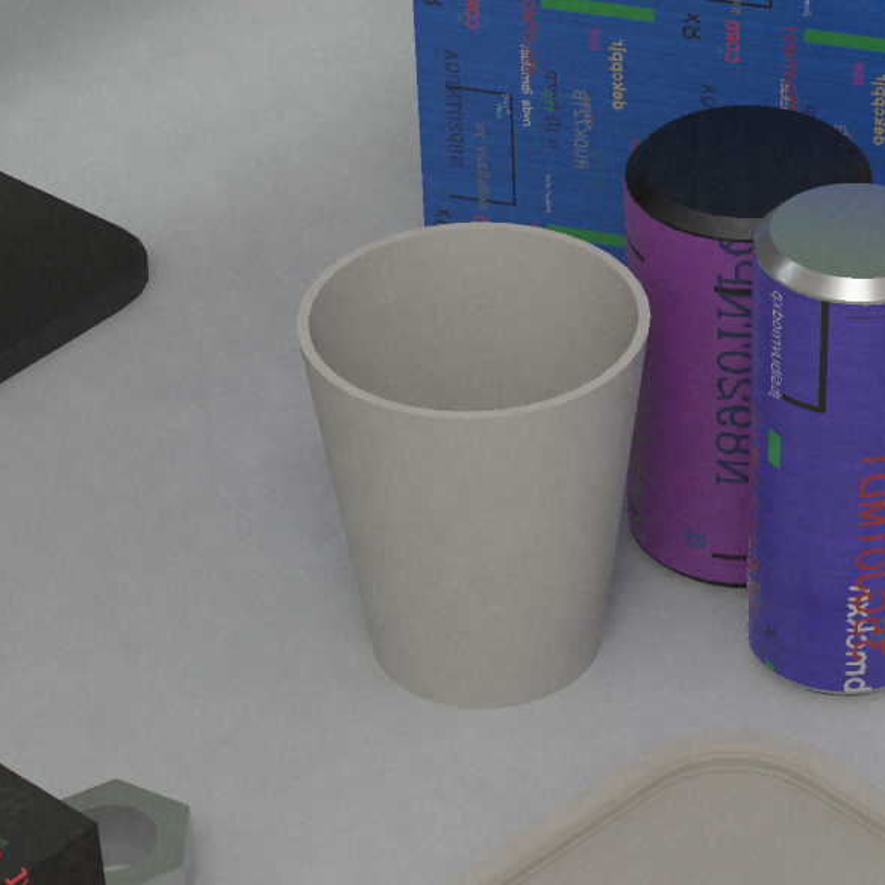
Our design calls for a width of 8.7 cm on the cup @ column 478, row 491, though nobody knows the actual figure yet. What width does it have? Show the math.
Distance from the camera ≈ 86.8 cm
Edges: (323, 440), (624, 486)
Span in pixels = √((624 - 323)² + (486 - 440)²) = 304 px
Focal length ≈ 3370 px
True span = distance from the camera × span in pixels / focal length = 86.8 × 304 / 3370 = 7.8 cm
